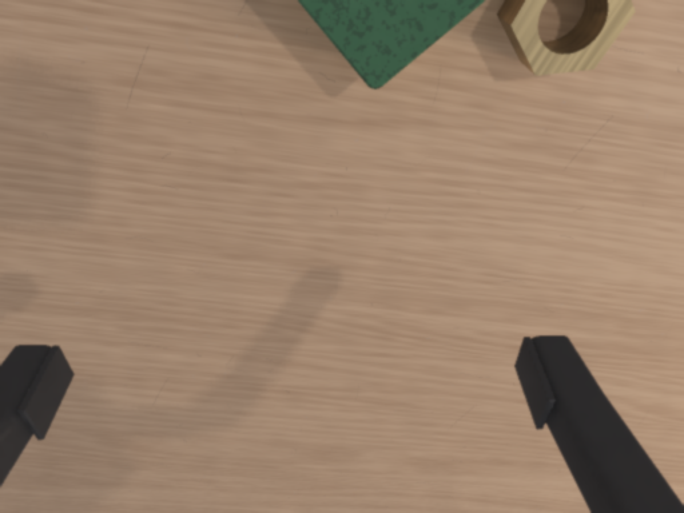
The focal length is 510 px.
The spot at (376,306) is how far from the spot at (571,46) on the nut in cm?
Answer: 13.3 centimetres
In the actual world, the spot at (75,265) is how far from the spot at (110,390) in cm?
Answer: 8.4 centimetres
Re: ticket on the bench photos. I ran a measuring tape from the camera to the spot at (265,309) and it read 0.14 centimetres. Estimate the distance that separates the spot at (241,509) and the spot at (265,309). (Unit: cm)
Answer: 18.1 centimetres
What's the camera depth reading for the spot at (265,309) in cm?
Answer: About 24.3 centimetres, going by the photo. Is 0.14 centimetres a typo?
